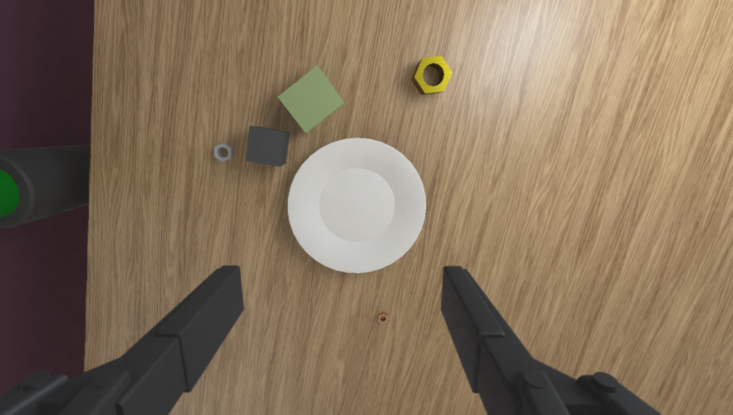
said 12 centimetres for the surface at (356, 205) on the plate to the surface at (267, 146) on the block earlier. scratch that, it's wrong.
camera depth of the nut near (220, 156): 40 centimetres
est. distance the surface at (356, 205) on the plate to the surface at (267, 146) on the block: 13 centimetres
